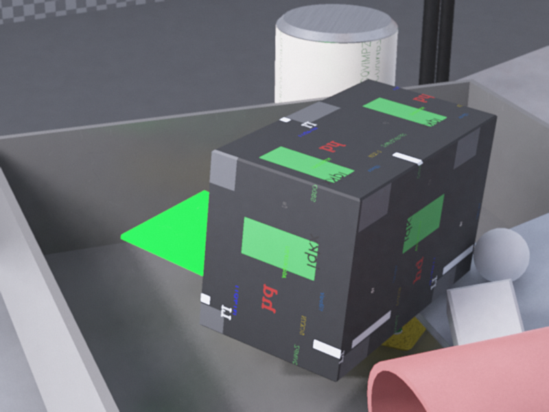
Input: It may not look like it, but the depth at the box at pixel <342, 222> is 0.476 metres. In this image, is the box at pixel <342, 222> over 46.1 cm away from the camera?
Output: Yes
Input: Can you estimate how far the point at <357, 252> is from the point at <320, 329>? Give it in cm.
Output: Taking depth into account, the point at <320, 329> and the point at <357, 252> are 4 cm apart.
